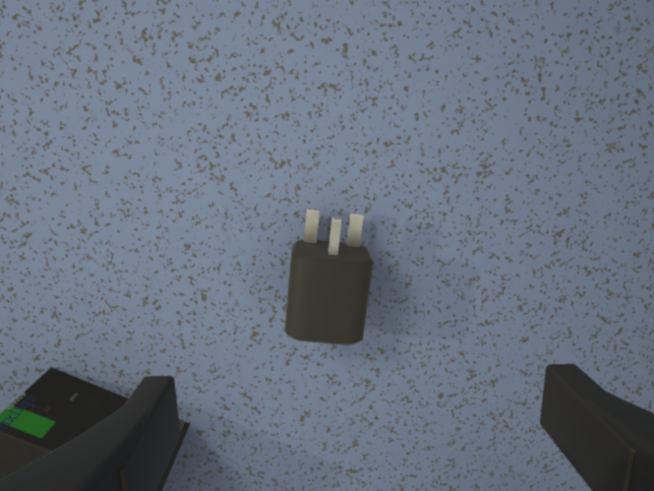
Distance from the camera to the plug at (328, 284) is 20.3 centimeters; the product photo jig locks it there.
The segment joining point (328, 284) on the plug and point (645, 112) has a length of 17.9 centimeters.
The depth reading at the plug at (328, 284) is 20.3 centimeters.
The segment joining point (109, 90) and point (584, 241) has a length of 25.3 centimeters.
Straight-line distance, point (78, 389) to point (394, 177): 20.4 centimeters.
